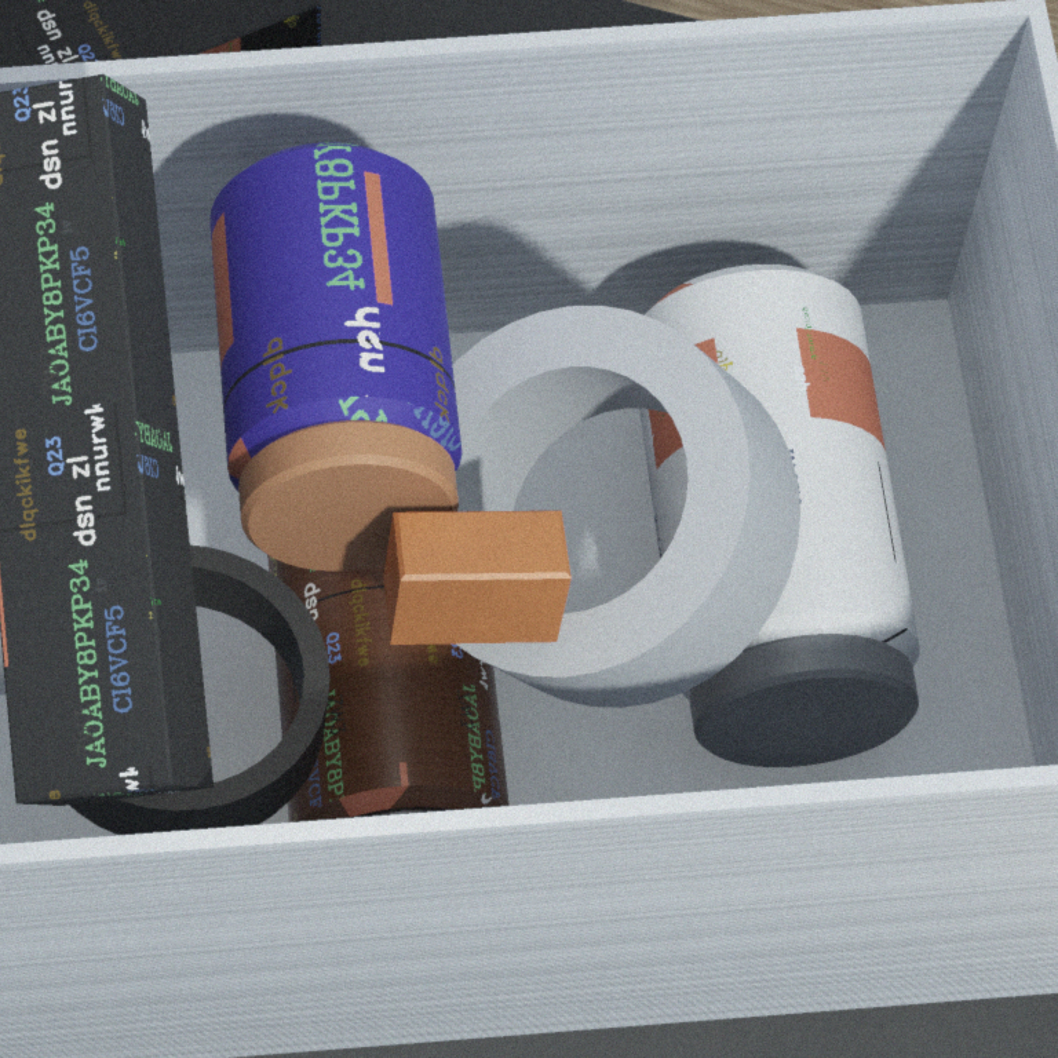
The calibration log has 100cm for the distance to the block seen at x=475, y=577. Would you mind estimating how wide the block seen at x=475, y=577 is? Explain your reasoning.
Distance from the camera = 100.0 cm (your figure)
Opposite edges: (383, 578), (569, 575)
Span in the image = √((569 - 383)² + (578 - 575)²) = 186 px
Focal length ≈ 3550 px
Actual span = distance from the camera × span in the image / focal length = 100.0 × 186 / 3550 = 5.2 cm
